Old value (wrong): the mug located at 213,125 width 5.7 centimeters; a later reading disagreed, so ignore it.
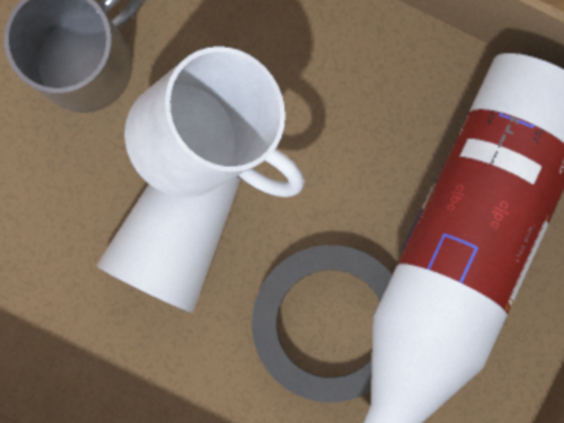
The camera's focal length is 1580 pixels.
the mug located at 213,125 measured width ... 10.6 centimeters
